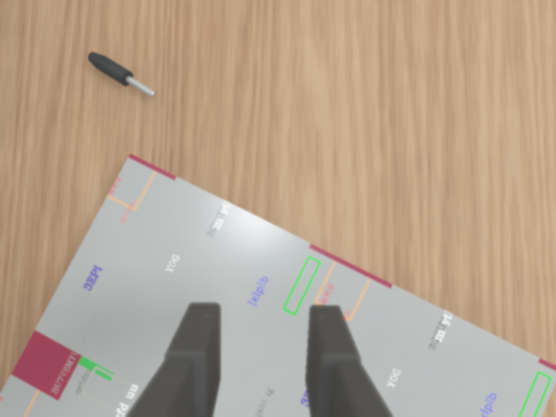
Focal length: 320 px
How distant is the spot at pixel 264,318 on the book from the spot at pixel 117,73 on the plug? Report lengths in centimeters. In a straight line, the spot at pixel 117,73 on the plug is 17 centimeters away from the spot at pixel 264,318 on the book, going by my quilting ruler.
17 centimeters.
